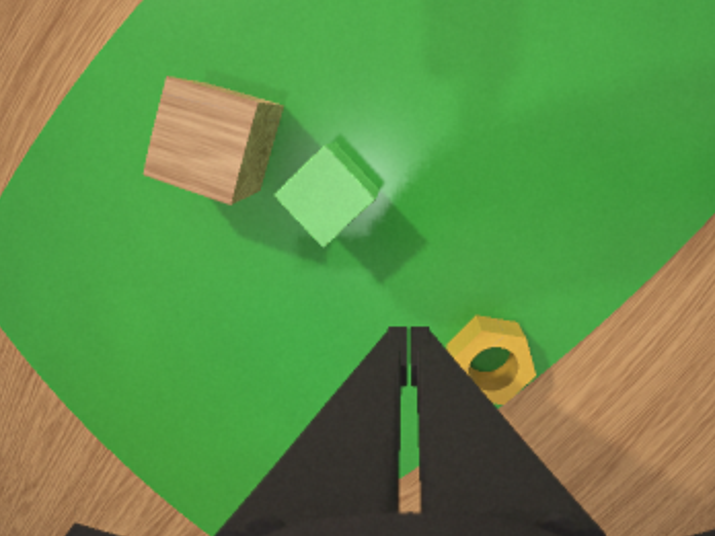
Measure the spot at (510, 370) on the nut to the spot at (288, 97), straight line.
0.146 meters

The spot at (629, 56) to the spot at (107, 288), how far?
0.257 meters

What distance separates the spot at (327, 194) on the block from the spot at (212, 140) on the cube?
0.044 meters

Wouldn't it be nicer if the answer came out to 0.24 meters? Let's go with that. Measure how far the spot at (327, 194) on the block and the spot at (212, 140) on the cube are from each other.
0.044 meters

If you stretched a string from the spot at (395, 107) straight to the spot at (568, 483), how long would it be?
0.208 meters

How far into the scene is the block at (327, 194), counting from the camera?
0.172 meters

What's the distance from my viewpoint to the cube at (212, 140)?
0.161 meters

